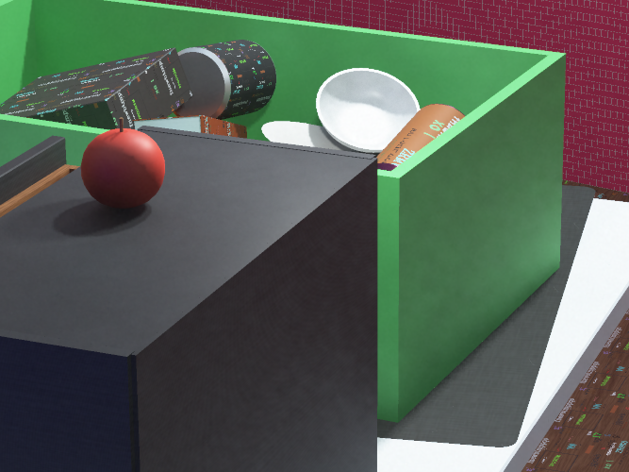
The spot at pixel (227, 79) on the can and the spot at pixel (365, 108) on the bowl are 14 cm apart.
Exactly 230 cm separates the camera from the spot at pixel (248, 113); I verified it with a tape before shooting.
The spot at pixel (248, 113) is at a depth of 230 cm.
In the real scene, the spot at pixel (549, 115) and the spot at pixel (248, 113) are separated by 31 cm, point to point.
